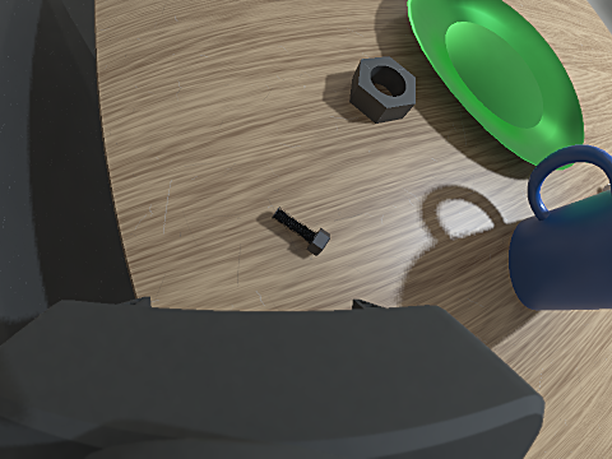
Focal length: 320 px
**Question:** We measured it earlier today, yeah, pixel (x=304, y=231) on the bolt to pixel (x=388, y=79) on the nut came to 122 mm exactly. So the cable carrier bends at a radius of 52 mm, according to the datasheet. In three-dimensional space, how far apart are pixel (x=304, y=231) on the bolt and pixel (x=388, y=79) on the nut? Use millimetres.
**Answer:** 122 mm

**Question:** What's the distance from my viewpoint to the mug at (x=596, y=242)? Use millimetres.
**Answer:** About 125 mm

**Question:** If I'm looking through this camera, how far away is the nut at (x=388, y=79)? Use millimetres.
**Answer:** About 198 mm

